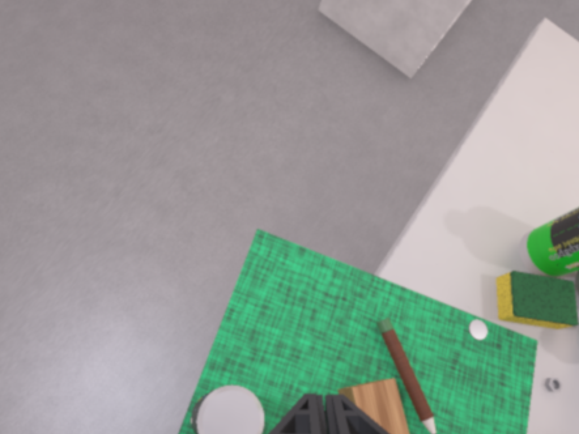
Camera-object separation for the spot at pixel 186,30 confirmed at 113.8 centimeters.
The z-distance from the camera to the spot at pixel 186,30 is 113.8 centimeters.
